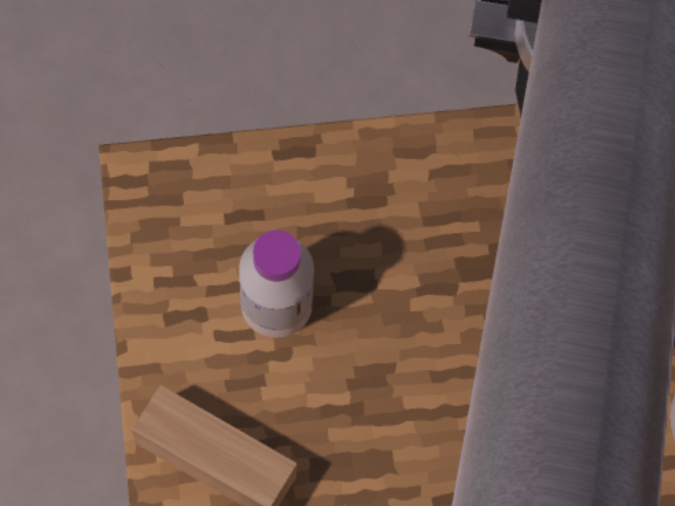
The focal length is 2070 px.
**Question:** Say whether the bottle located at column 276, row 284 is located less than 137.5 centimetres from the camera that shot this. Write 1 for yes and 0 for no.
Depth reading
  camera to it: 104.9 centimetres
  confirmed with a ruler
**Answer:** 1

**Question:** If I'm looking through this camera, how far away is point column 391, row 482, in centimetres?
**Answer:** 108.2 centimetres

